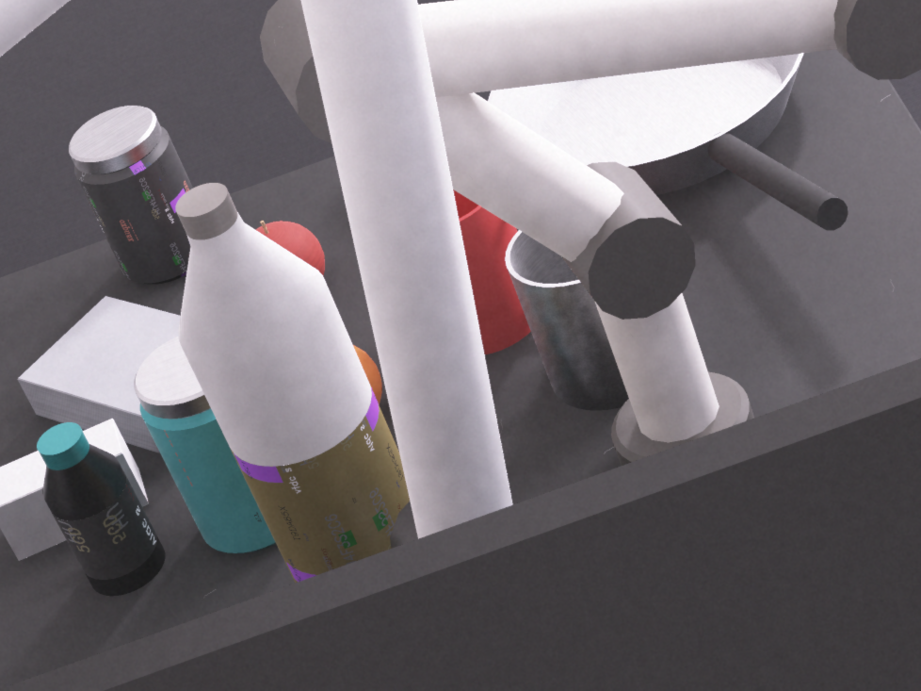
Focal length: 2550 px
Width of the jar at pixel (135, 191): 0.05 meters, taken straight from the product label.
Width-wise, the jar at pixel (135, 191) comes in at 0.05 meters.
